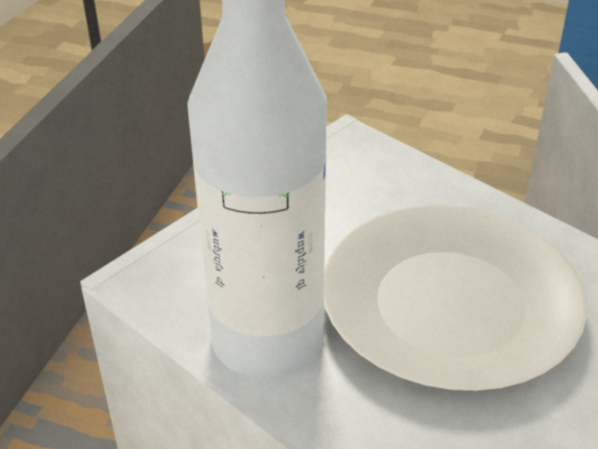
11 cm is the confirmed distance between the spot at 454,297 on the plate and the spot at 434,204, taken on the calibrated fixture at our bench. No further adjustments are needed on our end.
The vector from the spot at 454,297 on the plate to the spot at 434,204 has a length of 11 cm.
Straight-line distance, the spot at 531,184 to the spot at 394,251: 39 cm.
